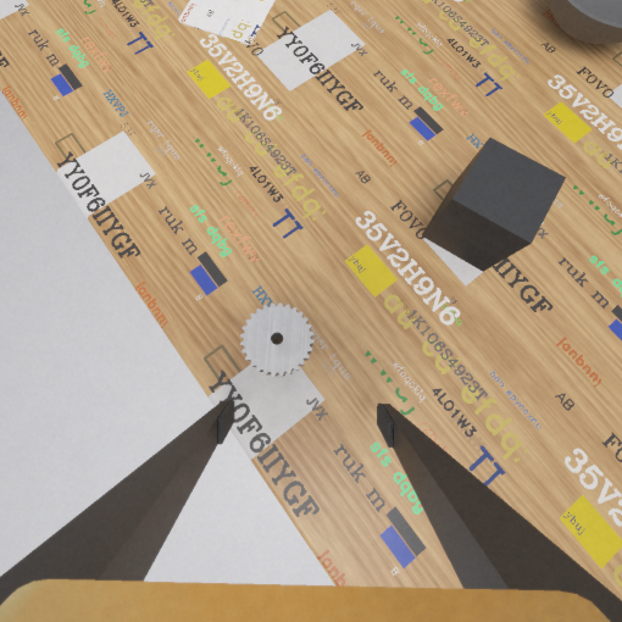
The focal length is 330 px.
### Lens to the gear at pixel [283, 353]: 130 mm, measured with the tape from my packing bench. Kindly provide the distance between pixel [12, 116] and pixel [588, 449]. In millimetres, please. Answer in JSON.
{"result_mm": 1365}

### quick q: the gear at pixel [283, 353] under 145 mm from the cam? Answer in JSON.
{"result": true}

